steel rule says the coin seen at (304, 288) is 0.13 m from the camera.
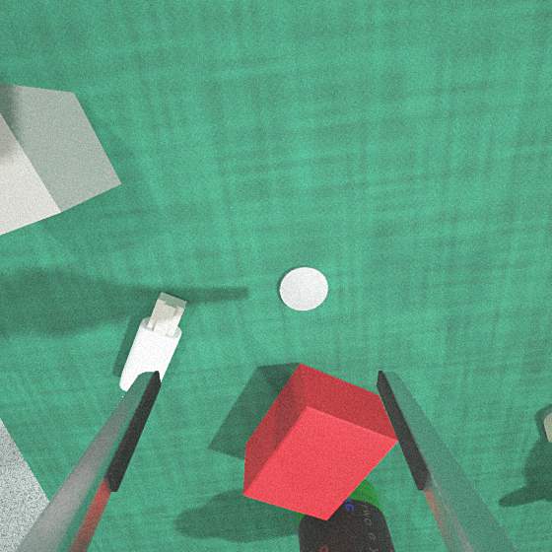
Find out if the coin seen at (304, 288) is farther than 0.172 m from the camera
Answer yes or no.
no
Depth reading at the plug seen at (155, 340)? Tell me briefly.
The plug seen at (155, 340) is at a depth of 0.128 m.
